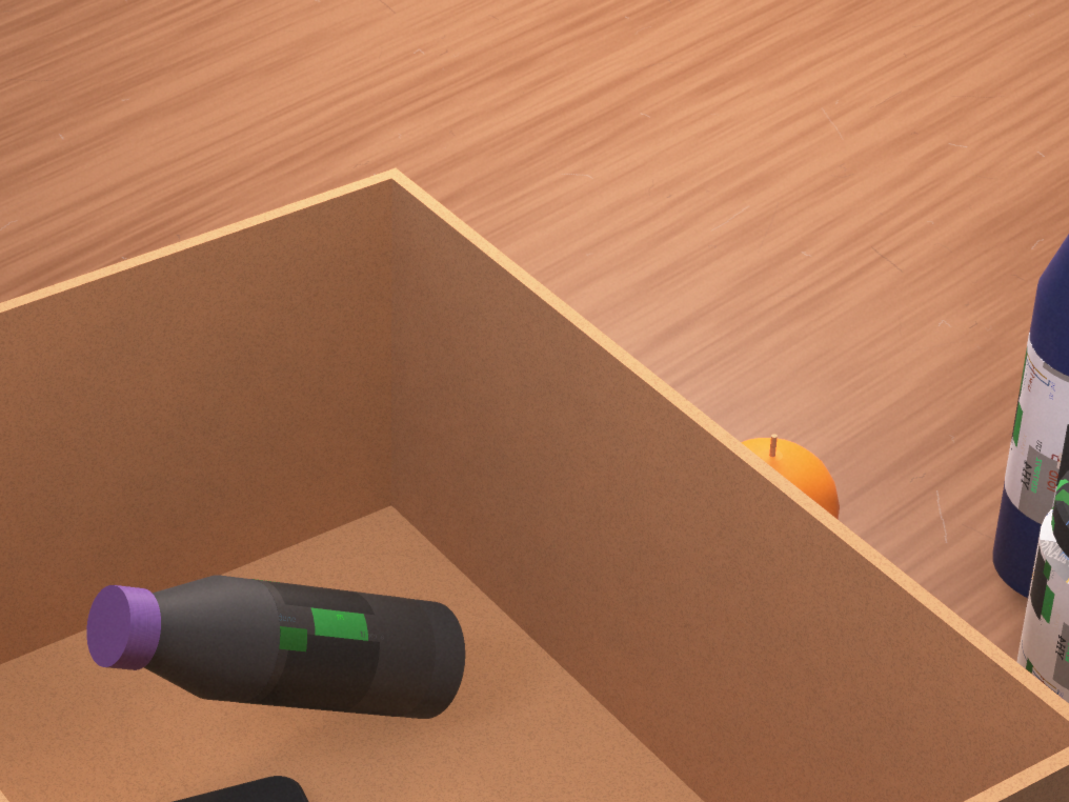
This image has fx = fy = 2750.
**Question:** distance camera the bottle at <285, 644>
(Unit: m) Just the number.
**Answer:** 1.02

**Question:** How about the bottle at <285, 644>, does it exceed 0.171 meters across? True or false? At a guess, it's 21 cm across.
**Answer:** false

